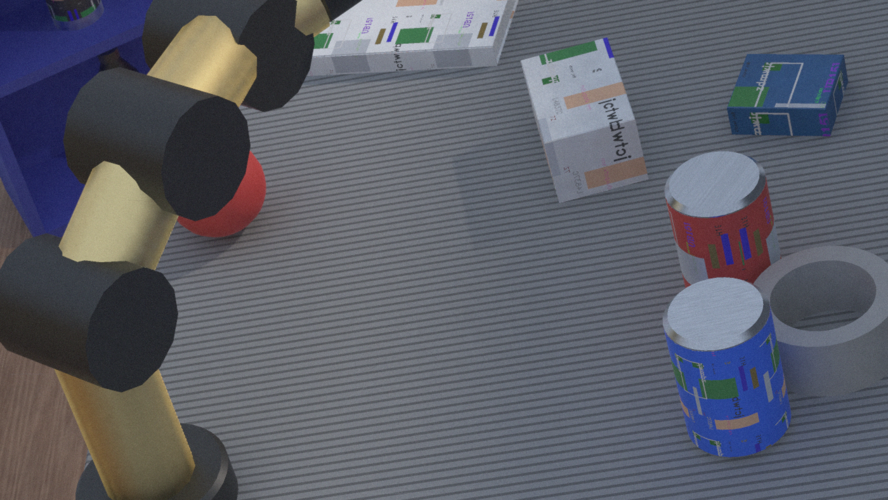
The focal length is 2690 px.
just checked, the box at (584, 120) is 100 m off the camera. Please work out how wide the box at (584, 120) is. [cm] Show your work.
100 m can't be right, so I'll go by the picture.
Distance from the camera ≈ 211.7 cm
Edge pixels: (539, 132), (630, 107)
Span in the image = sqrt((630 - 539)^2 + (132 - 107)^2) = 94 px
Real span = distance from the camera * span in the image / focal length = 211.7 * 94 / 2690 = 7.4 cm
